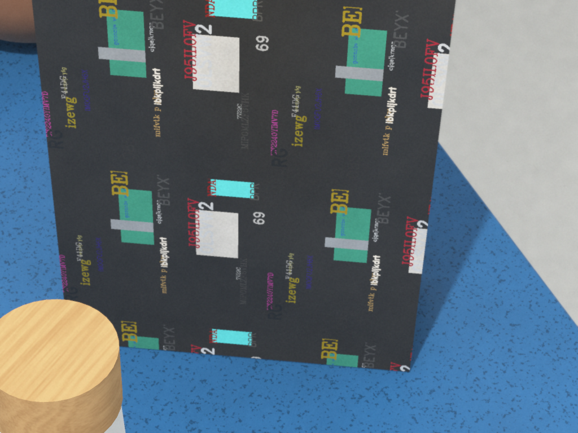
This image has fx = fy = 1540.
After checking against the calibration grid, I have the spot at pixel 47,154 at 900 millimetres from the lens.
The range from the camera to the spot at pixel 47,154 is 900 millimetres.
